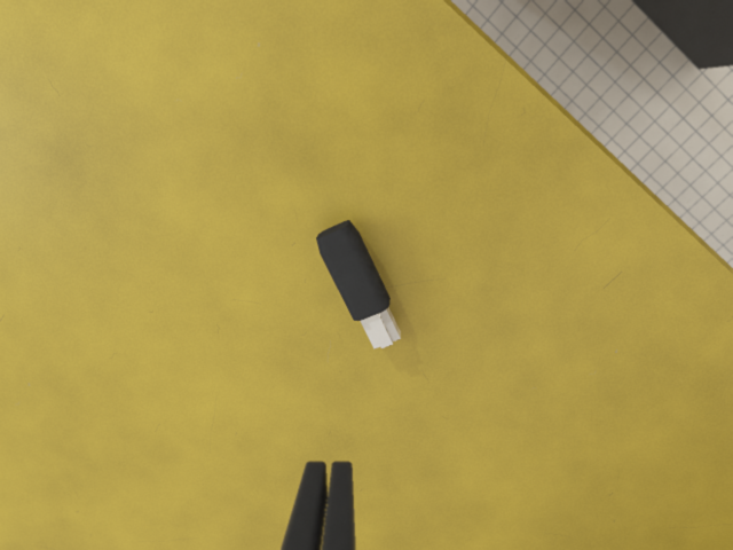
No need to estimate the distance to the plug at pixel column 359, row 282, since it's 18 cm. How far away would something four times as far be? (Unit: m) 0.72 m
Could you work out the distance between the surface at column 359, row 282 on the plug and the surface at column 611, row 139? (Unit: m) 0.789 m
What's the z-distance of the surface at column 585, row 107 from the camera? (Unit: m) 0.809 m
